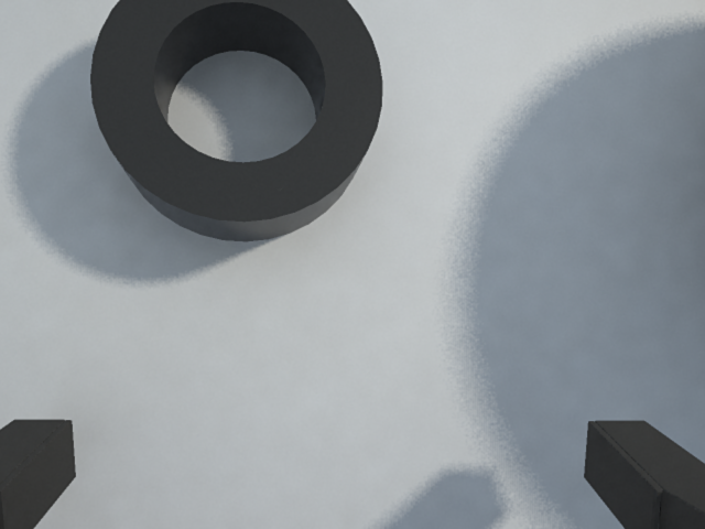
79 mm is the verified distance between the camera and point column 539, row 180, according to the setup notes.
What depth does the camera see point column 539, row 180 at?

79 mm.

